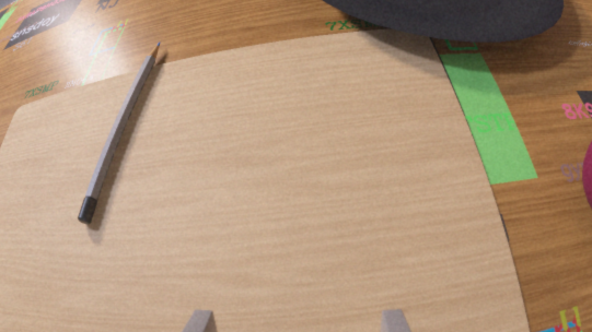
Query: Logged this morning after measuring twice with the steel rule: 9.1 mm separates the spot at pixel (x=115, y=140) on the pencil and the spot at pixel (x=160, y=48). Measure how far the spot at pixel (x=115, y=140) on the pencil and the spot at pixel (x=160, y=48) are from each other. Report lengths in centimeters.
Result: That 9.1 mm doesn't fit this picture. I'd estimate 9.1 centimetres.
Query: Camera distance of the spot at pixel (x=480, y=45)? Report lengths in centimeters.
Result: 21.2 centimetres
